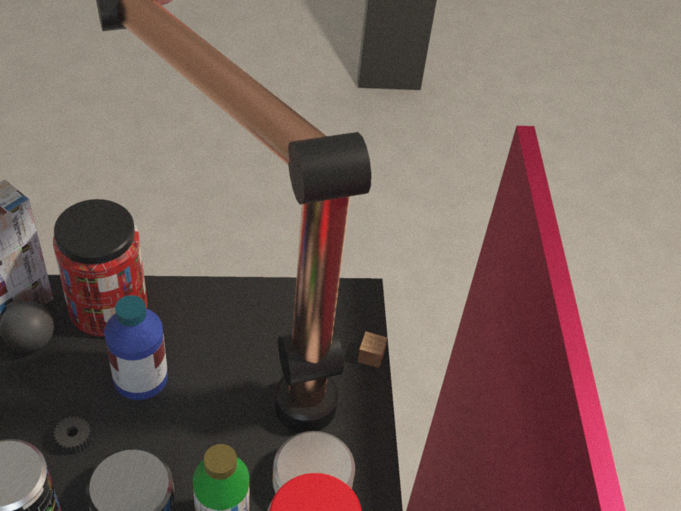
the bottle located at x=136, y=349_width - 6 cm
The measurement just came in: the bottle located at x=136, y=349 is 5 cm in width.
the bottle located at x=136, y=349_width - 5 cm
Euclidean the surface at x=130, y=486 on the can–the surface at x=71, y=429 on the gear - 10 cm
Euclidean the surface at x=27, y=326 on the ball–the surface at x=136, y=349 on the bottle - 13 cm
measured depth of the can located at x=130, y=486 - 87 cm
